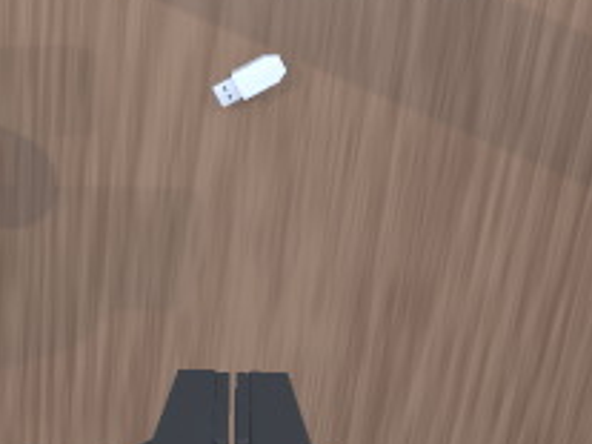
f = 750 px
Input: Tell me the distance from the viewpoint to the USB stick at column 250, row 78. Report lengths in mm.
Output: Its depth is about 375 millimetres.
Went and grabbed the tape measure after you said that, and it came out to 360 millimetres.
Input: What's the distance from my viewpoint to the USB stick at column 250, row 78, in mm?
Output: The camera is 360 millimetres from the USB stick at column 250, row 78.
